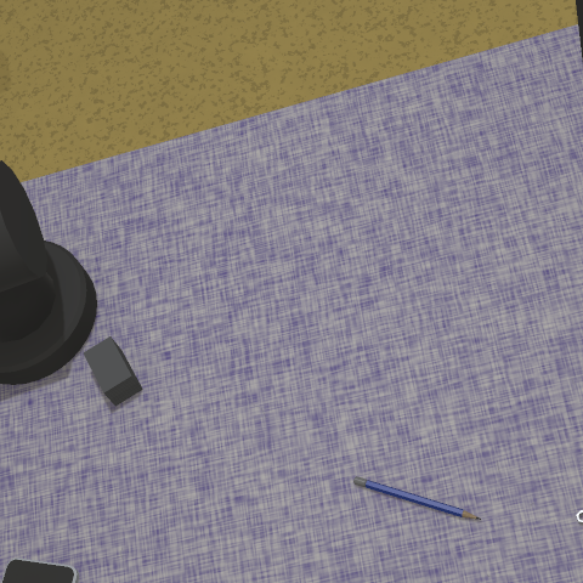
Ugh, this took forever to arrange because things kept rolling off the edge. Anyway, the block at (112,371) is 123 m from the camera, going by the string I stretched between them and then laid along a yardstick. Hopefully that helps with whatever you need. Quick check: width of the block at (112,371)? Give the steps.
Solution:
123 m can't be right, so I'll go by the picture.
Distance: about 123.5 cm
Edges: (97, 379), (127, 363)
Span in the image = sqrt((127 - 97)^2 + (379 - 363)^2) = 34 px
Focal length: about 1360 px
Physical span = distance * span in the image / focal length = 123.5 * 34 / 1360 = 3.1 cm
